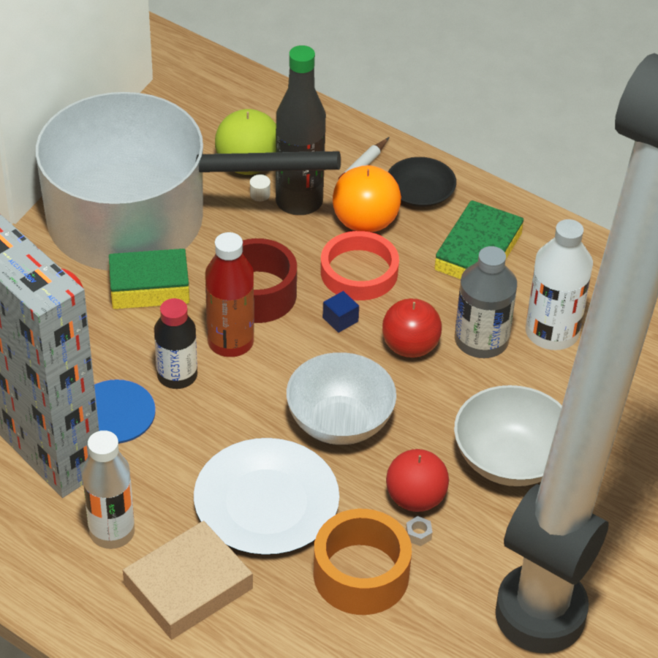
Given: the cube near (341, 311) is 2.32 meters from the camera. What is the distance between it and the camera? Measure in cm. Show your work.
Distance = 232.0 cm, as given
Answer: 232.0 cm
